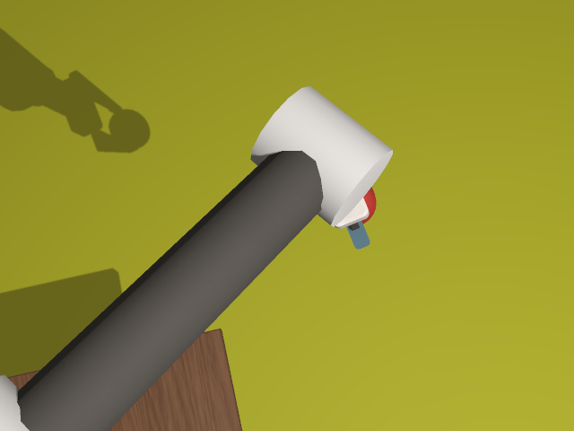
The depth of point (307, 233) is 210.8 centimetres.
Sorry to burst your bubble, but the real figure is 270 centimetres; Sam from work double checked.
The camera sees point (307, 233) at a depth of 270 centimetres.
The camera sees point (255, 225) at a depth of 66.5 centimetres.
